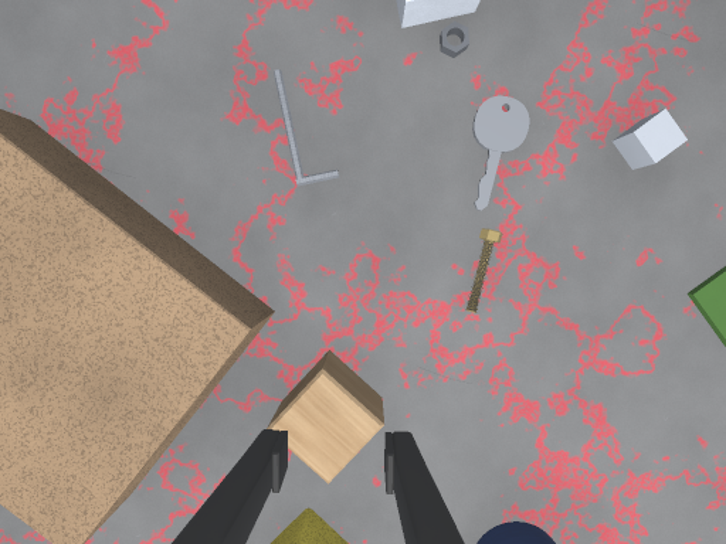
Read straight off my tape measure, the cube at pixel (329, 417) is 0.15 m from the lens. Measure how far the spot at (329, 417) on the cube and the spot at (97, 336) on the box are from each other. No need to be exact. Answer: 0.08 m
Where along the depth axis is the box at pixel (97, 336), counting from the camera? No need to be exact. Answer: 0.14 m
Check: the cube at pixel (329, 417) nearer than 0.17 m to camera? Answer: yes
